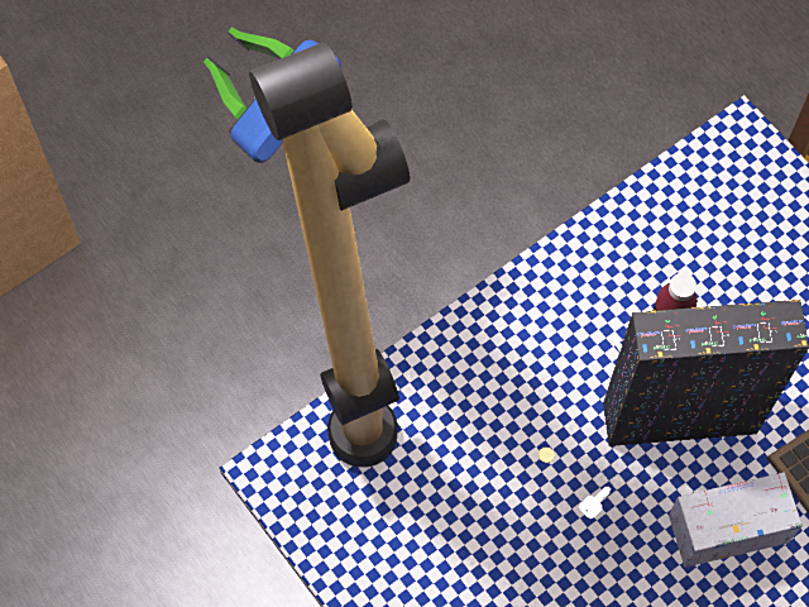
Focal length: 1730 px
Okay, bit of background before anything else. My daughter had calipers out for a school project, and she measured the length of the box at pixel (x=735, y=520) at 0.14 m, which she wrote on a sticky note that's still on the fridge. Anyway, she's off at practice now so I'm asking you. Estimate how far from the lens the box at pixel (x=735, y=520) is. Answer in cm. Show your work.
Physical span = 14.0 cm (from the question)
Endpoints: (674, 533), (794, 505)
Span in pixels = √((794 − 674)² + (533 − 505)²) = 123 px
Distance from the camera = focal length × physical span ÷ span in pixels = 1730 × 14.0 ÷ 123 = 196.9 cm
